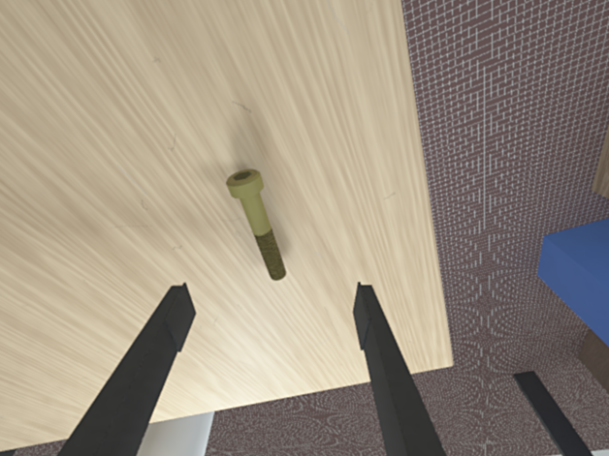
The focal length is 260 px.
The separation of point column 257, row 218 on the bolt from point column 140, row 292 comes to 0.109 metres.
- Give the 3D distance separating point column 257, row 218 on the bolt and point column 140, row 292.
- 0.109 metres
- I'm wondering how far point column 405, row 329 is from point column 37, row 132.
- 0.24 metres
